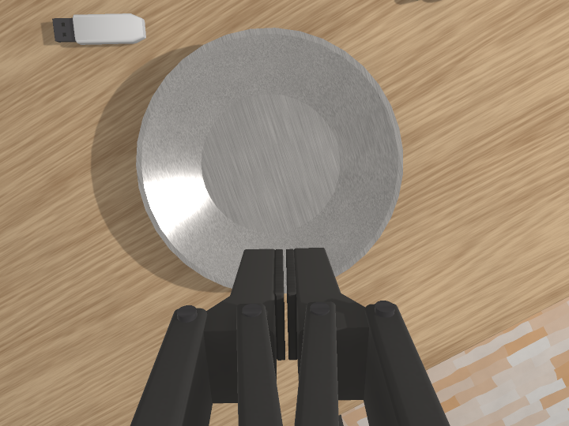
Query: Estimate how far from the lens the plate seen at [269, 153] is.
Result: about 0.267 m
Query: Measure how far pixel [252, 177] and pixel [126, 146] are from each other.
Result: about 0.078 m
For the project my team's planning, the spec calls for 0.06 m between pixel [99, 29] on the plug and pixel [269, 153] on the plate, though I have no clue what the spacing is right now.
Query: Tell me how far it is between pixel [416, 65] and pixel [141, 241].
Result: about 0.199 m
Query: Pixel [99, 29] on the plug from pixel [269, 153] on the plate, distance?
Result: about 0.115 m
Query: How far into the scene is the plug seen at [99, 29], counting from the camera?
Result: about 0.245 m
